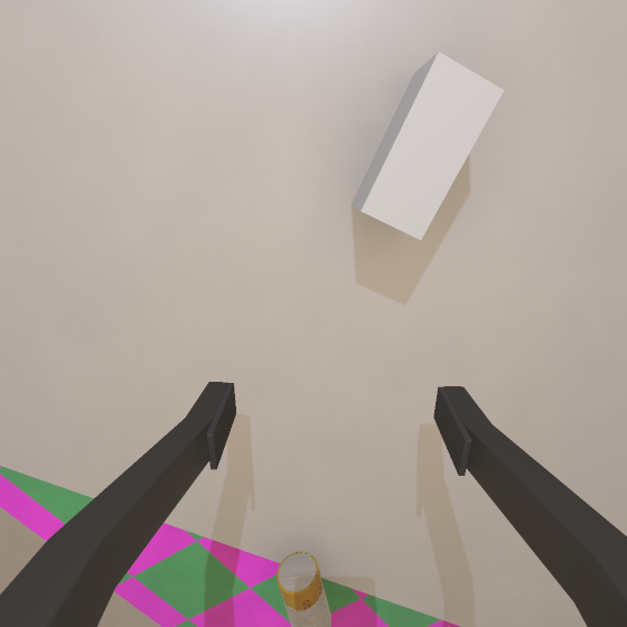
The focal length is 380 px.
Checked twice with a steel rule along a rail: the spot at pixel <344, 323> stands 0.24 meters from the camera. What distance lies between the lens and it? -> Relative to the camera, the spot at pixel <344, 323> sits at a depth of 0.24 meters.
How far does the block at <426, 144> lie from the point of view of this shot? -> Seen from the camera, the block at <426, 144> lies at a depth of 0.17 meters.
